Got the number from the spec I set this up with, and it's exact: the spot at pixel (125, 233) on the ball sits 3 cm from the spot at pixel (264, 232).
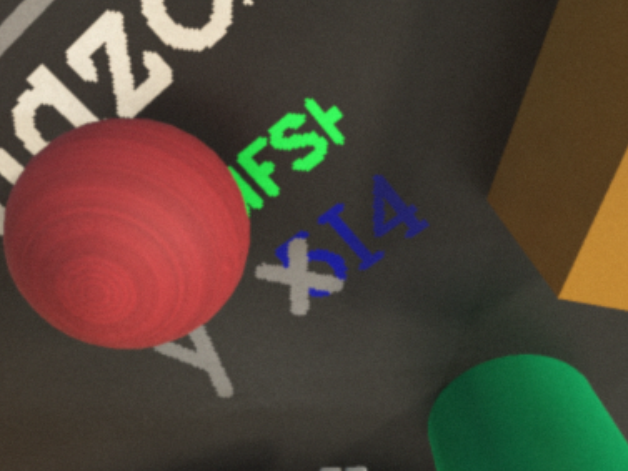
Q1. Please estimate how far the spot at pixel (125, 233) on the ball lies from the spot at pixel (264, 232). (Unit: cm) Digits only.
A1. 3

